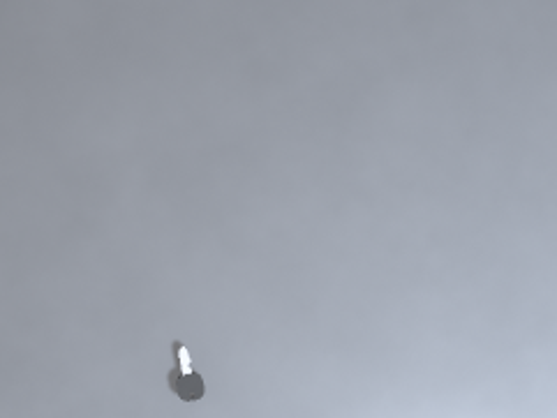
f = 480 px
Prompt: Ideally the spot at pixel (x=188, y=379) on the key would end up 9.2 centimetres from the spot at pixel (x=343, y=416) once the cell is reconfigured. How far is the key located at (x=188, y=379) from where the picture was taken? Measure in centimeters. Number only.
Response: 31.8

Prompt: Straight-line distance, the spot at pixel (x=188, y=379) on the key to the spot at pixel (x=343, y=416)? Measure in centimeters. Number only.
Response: 11.6

